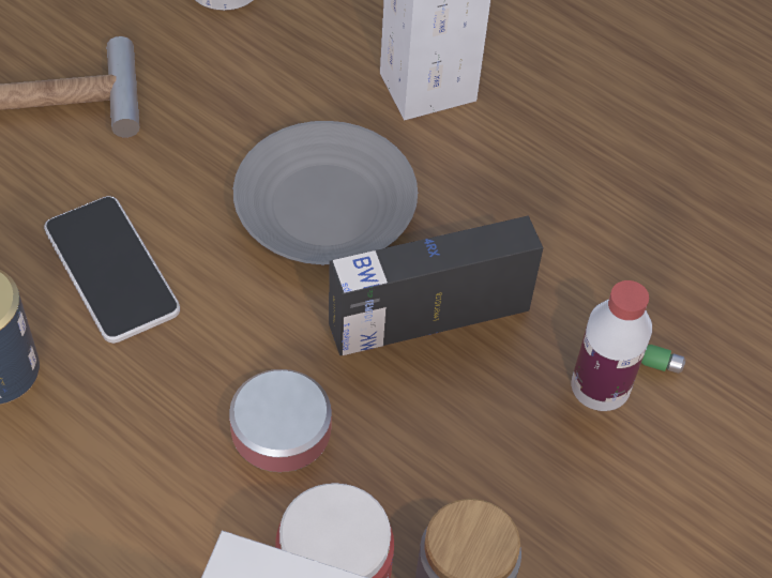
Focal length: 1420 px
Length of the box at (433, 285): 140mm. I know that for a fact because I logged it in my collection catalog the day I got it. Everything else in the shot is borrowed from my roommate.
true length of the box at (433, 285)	140mm
